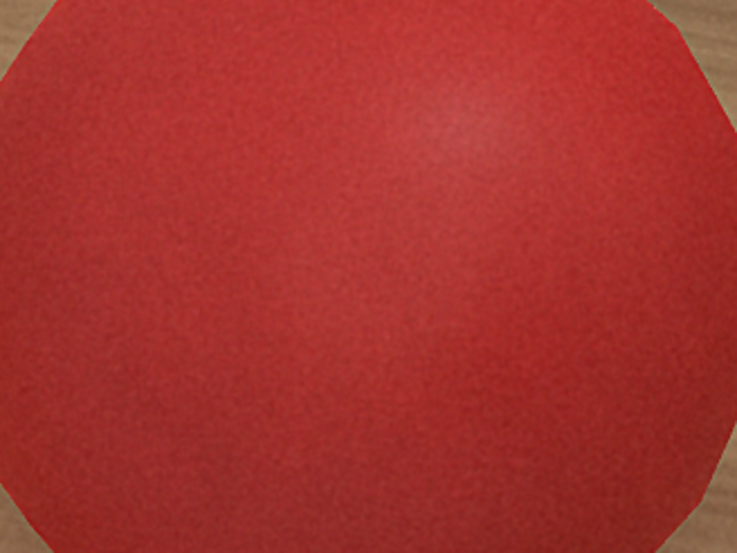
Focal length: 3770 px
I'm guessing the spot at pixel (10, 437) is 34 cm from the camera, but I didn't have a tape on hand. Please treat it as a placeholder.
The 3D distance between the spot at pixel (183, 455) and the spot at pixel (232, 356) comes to 1.1 cm.
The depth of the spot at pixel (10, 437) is 34.2 cm.
